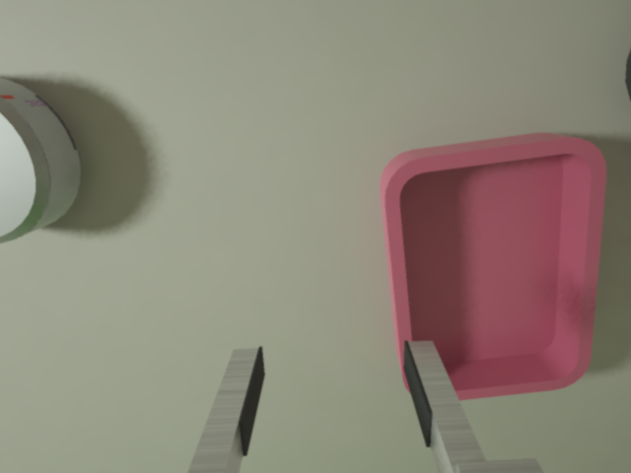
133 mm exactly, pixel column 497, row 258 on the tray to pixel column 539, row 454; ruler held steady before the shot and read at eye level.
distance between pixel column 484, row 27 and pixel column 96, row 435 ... 290 mm
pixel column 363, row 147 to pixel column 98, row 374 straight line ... 186 mm
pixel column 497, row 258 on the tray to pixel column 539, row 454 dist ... 133 mm
